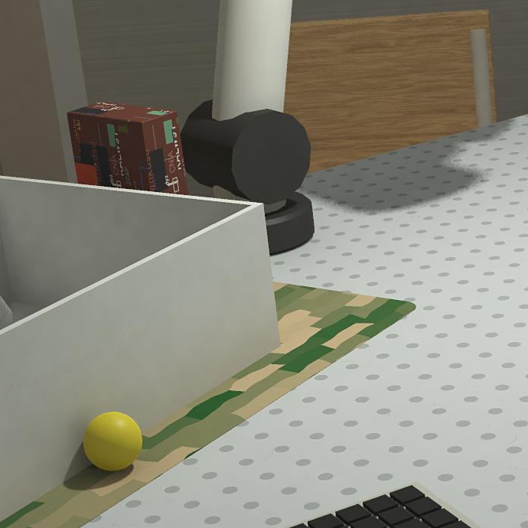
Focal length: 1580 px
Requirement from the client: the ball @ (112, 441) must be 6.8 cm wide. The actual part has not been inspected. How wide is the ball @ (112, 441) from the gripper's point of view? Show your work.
Distance from the camera ≈ 106.4 cm
Endpoints: (83, 441), (141, 441)
Apparent size = 141 - 83 = 58 px
Actual size = distance from the camera * apparent size / focal length = 106.4 * 58 / 1580 = 3.9 cm
